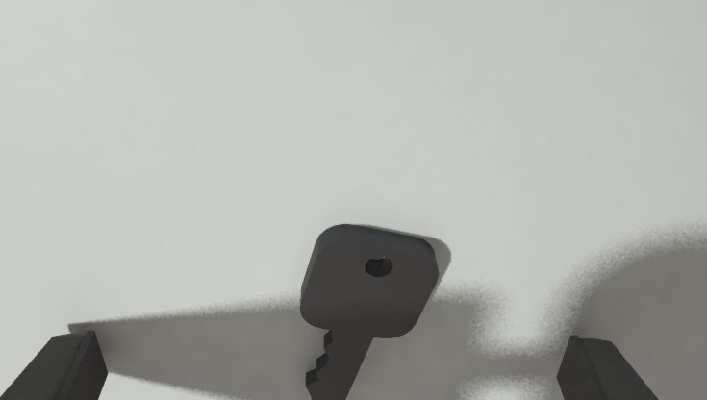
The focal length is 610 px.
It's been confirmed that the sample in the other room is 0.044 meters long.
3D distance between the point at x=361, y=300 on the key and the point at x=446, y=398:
0.034 meters
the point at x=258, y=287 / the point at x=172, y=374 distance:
0.026 meters
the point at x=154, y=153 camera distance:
0.078 meters
